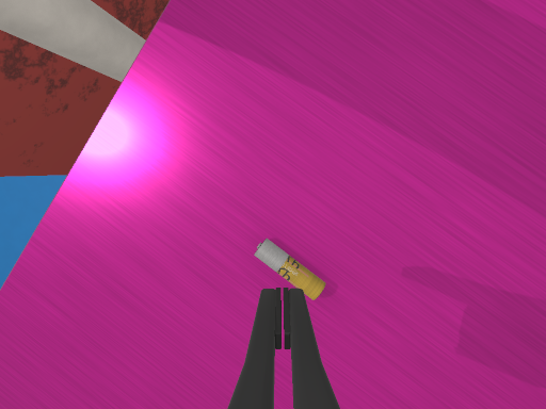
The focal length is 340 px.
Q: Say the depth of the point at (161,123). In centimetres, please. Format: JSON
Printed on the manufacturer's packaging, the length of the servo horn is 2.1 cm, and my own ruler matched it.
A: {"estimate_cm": 23.8}
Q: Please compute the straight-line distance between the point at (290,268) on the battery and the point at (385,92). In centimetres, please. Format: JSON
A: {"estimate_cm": 12.8}
